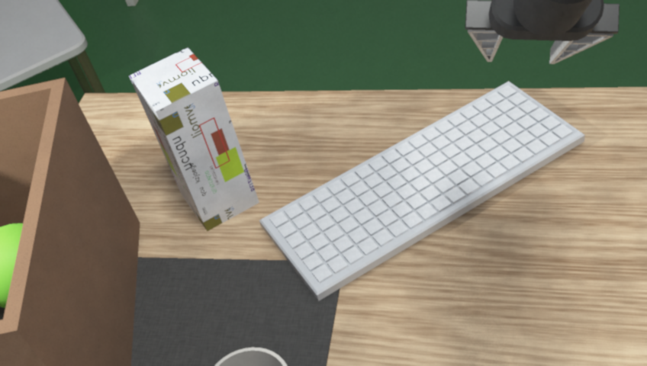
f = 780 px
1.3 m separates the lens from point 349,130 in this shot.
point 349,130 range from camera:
1.3 m
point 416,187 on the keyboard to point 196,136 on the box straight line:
0.329 m
